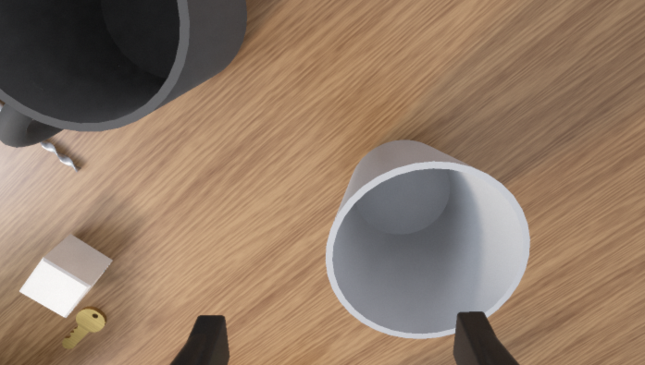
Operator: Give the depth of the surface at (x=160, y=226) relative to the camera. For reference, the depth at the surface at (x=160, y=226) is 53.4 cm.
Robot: 53.4 cm
